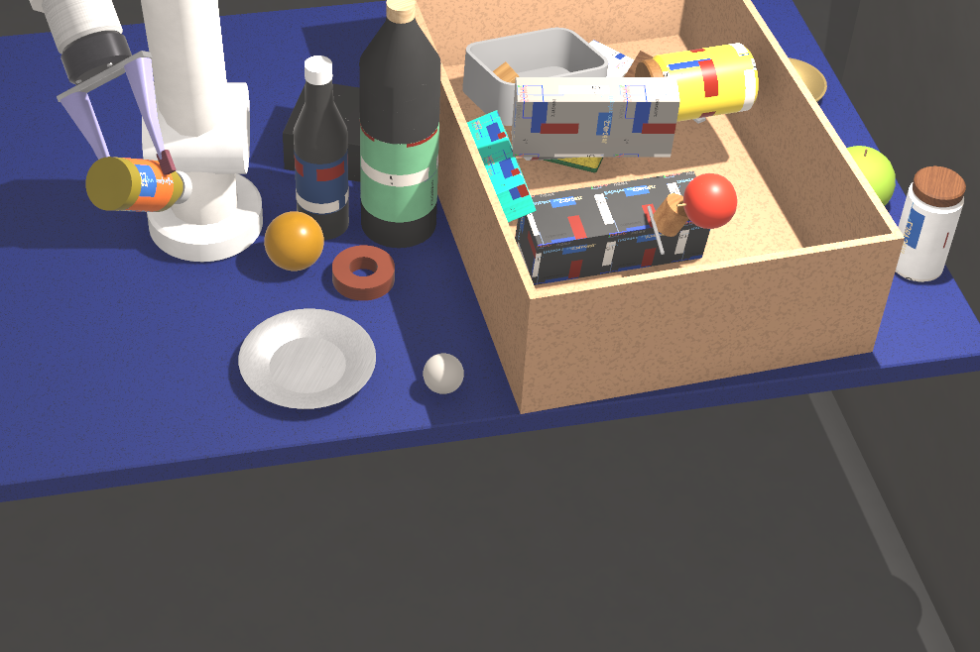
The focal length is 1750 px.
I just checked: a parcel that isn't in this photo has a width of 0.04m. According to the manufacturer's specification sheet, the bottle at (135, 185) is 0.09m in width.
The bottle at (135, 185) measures 0.09m across.
